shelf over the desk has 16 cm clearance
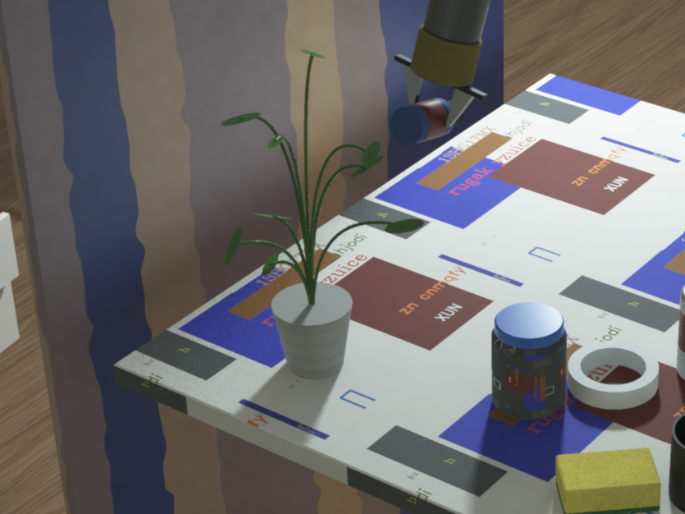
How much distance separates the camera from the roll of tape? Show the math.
True size ~ 10.3 cm
Edges: (568, 375), (658, 375)
Apparent size = 658 - 568 = 90 px
Focal length ~ 2030 px
Depth = focal length * true size / apparent size = 2030 * 10.3 / 90 = 232.3 cm
